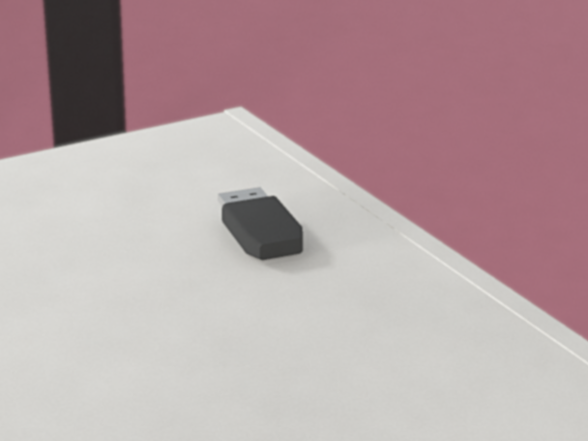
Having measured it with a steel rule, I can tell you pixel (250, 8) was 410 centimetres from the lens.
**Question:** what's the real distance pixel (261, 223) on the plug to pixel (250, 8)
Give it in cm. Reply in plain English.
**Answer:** It comes to 382.1 centimetres.

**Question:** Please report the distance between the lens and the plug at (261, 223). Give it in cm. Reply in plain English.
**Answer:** 35 centimetres from the camera.

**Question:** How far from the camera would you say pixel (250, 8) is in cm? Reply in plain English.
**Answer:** Depth: 410 centimetres.

